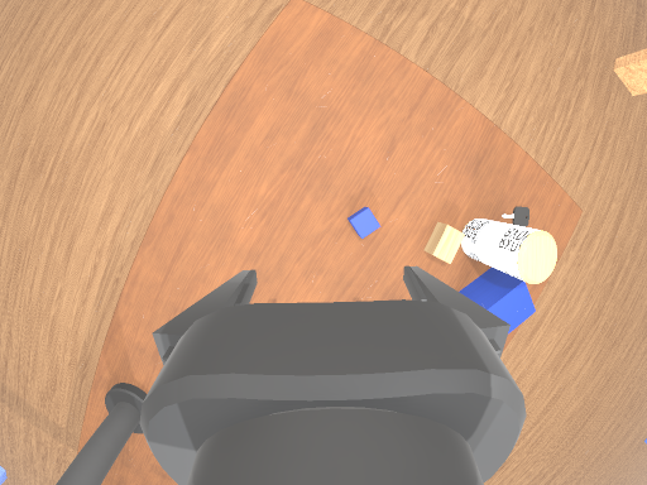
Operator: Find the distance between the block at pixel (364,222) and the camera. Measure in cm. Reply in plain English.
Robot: I'd say 36.1 cm.
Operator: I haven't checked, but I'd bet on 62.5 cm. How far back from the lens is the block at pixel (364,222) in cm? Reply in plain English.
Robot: Around 36.1 cm.
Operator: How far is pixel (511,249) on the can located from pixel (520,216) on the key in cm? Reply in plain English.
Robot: approx 14.8 cm
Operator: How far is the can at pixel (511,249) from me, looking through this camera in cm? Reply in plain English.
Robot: 28 cm, roughly.
